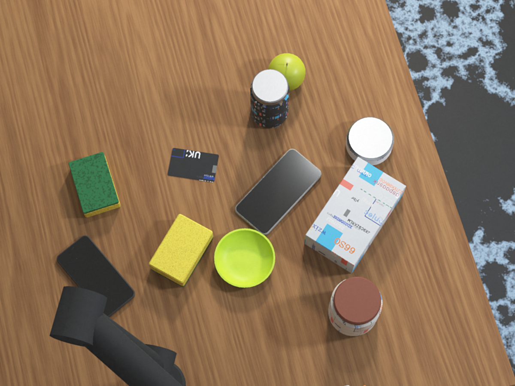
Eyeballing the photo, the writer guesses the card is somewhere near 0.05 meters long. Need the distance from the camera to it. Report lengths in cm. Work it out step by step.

Real size ≈ 8.5 cm
Opposite edges: (170, 161), (216, 168)
Size in the image = √((216 − 170)² + (168 − 161)²) = 47 px
Focal length ≈ 1110 px
Distance = focal length × real size ÷ size in the image = 1110 × 8.5 ÷ 47 = 200.7 cm
